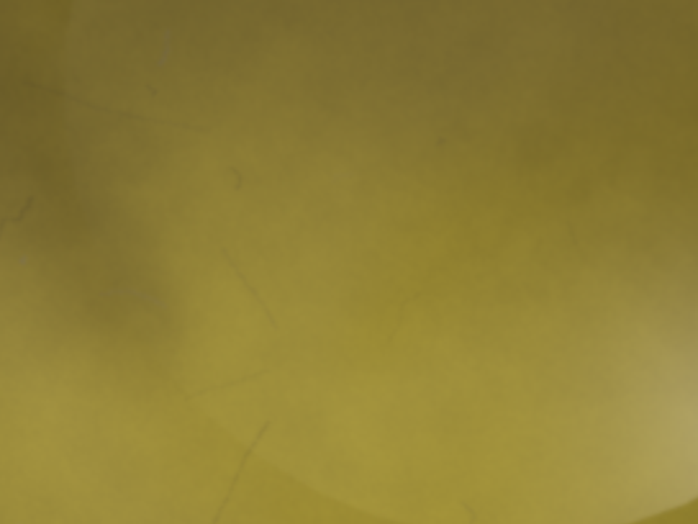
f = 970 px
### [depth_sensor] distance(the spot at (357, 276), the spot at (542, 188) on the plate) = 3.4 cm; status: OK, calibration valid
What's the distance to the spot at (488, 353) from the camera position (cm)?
Depth: 15.8 cm.

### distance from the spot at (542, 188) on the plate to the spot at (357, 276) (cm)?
I get 3.4 cm.

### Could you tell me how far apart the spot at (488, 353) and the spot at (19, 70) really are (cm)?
8.5 cm

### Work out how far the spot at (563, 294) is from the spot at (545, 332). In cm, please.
It comes to 0.7 cm.

